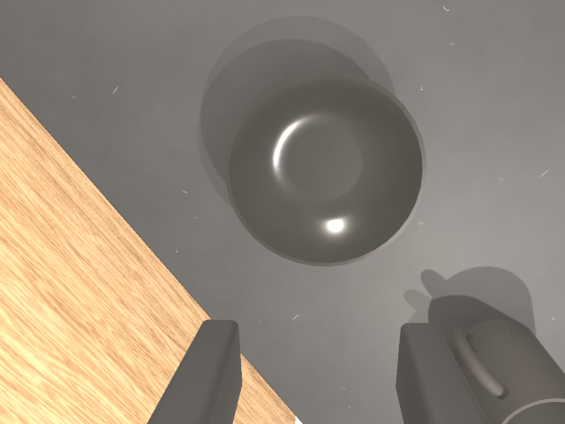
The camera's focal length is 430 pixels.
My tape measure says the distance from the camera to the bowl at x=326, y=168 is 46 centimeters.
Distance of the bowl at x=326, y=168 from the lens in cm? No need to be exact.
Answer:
The depth is 46 centimeters.
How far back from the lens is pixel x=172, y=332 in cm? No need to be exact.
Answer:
Depth: 125 centimeters.
